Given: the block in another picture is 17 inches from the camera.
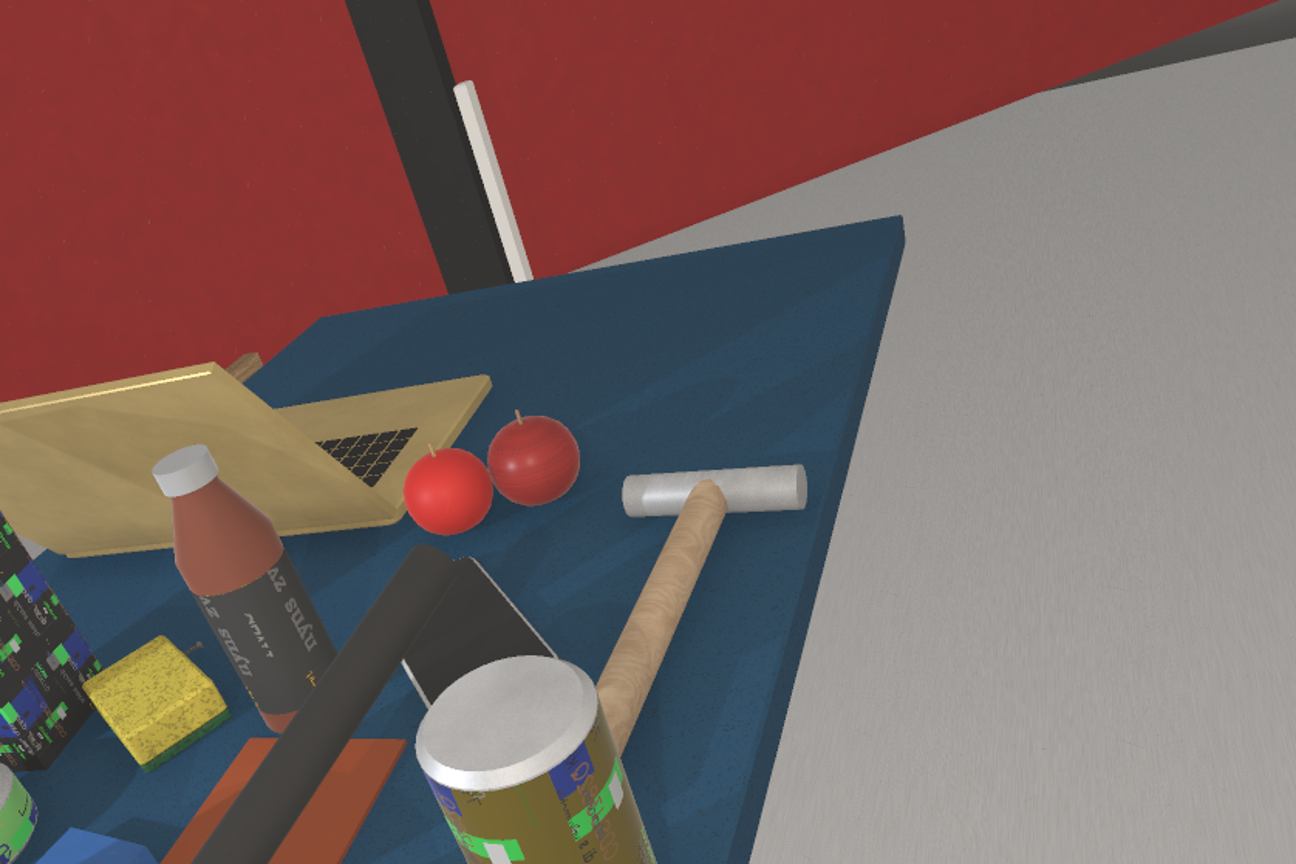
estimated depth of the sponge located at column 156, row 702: 24 inches.
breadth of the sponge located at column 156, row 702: 2 inches.
